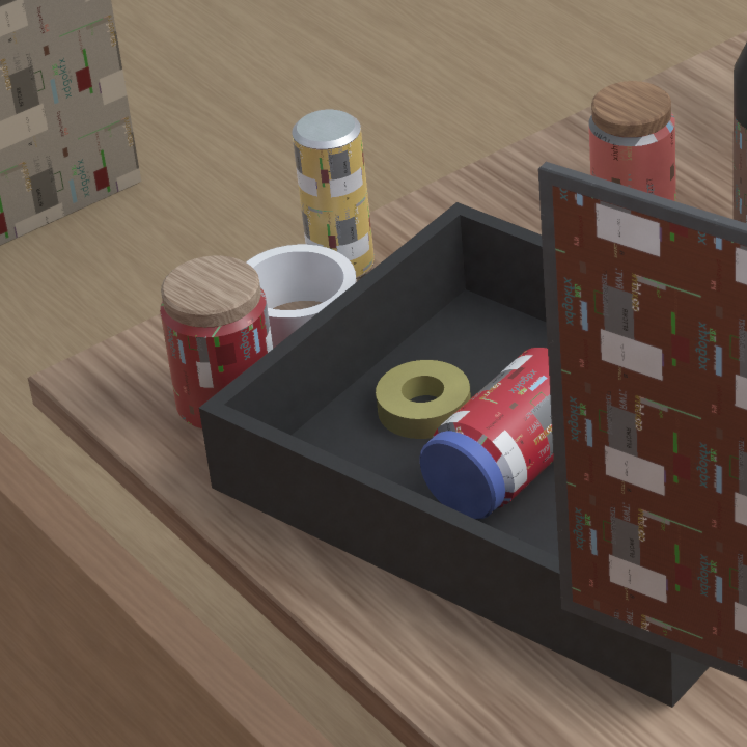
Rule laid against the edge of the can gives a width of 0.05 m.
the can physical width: 0.05 m
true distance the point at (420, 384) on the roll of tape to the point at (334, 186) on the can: 0.18 m
